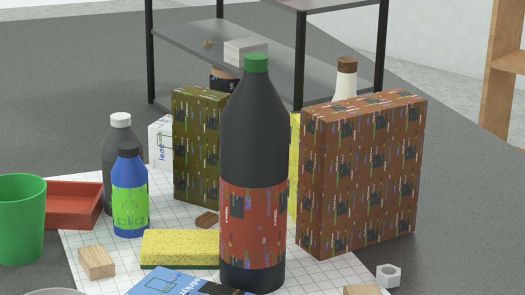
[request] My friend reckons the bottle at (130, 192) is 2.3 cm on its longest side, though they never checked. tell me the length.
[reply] 14.2 cm.
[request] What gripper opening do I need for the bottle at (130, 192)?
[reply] 5.2 cm.
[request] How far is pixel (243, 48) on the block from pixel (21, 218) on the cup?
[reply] 51.3 cm.
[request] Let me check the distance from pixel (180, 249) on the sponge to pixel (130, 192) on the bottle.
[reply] 11.6 cm.
